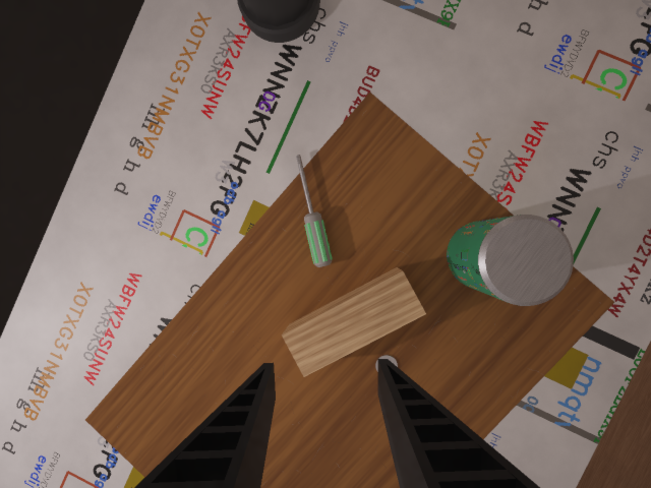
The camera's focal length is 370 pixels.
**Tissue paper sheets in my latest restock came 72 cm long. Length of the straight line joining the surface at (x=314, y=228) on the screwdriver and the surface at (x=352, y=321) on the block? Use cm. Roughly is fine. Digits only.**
11

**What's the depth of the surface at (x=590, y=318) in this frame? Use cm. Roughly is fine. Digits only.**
40

